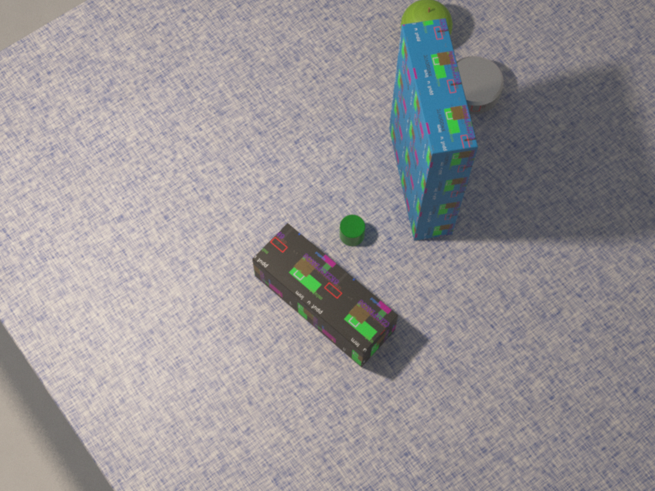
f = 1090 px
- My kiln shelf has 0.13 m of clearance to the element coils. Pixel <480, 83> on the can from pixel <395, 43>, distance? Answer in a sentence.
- Taking depth into account, pixel <480, 83> on the can and pixel <395, 43> are 0.16 m apart.
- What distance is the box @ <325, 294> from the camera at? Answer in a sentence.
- The box @ <325, 294> sits 1.48 m from the camera.
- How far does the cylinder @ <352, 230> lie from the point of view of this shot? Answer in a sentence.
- The camera sees the cylinder @ <352, 230> at a depth of 1.55 m.
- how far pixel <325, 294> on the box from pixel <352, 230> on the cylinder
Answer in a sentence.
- Between pixel <325, 294> on the box and pixel <352, 230> on the cylinder, the distance is 0.12 m.
